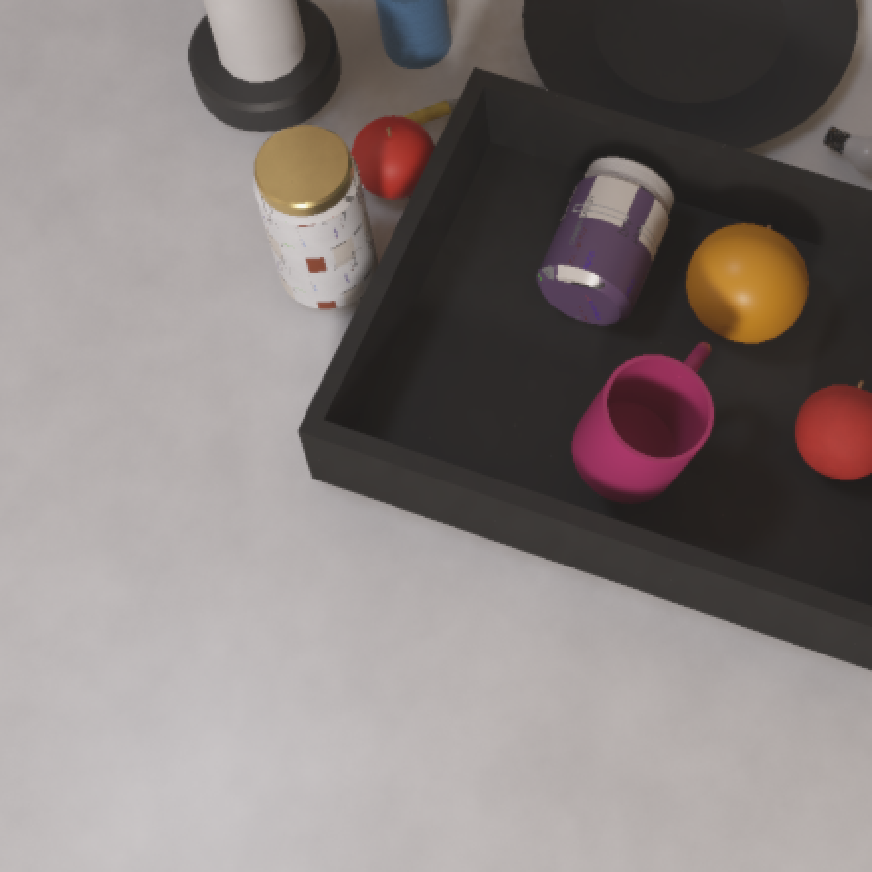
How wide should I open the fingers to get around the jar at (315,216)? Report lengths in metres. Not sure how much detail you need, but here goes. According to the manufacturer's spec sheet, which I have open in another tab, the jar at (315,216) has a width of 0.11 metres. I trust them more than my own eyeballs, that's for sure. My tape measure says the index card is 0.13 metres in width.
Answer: 0.11 metres, going by the figure you gave.
